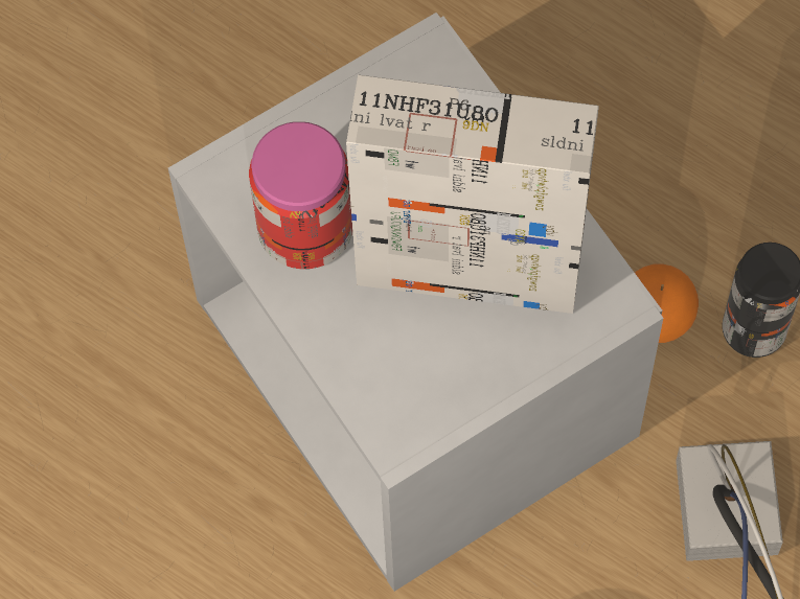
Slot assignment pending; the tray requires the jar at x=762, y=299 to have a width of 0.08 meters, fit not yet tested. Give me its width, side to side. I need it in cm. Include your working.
Depth ≈ 254.7 cm
Endpoints: (731, 290), (794, 308)
Apparent span = √((794 - 731)² + (308 - 290)²) = 66 px
Focal length ≈ 2690 px
Real span = depth · apparent span / focal length = 254.7 · 66 / 2690 = 6.2 cm
